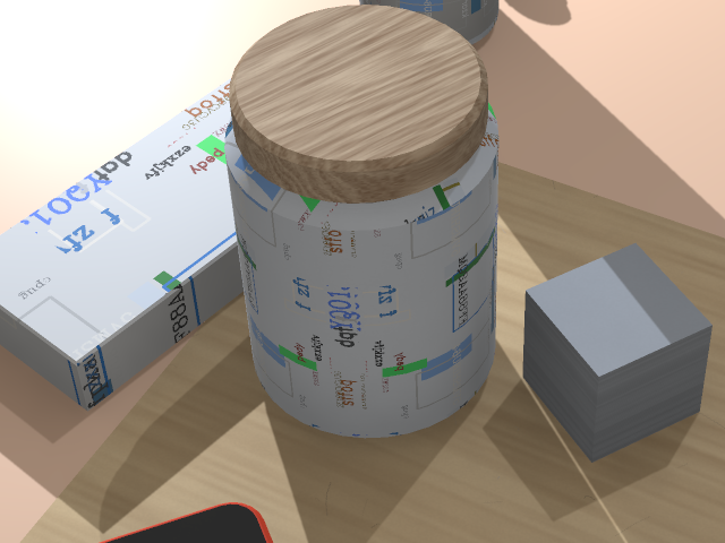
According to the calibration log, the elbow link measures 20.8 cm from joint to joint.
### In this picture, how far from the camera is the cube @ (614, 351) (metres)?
0.488 m

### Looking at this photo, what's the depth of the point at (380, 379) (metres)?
0.494 m

